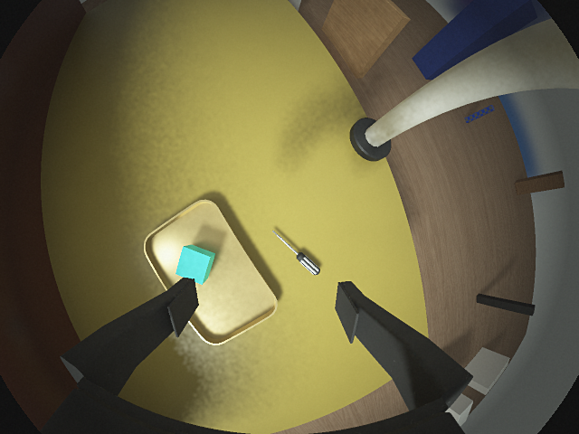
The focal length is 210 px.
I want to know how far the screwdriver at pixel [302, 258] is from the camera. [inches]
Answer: 13
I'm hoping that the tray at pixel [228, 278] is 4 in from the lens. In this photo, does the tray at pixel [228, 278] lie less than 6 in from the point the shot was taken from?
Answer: nope
